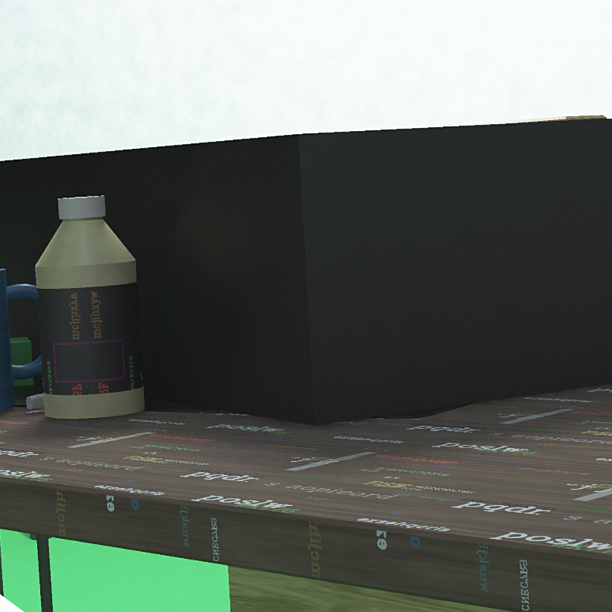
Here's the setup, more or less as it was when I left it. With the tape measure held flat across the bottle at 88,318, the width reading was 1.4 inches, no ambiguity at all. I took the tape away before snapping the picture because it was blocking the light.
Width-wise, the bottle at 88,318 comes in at 1.4 inches.
